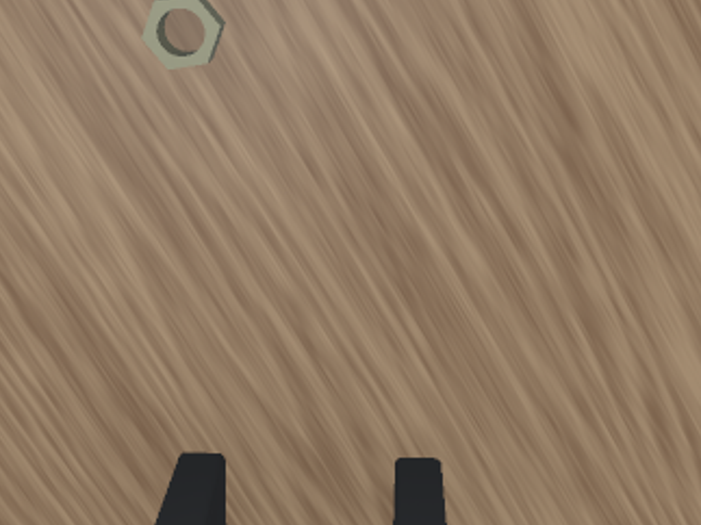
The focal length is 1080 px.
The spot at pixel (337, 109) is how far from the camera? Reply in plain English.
The range from the camera to the spot at pixel (337, 109) is 154 millimetres.
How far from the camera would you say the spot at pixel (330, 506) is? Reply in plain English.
The camera sees the spot at pixel (330, 506) at a depth of 175 millimetres.
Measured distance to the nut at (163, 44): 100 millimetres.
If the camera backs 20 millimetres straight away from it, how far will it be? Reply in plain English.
It works out to 120 millimetres.
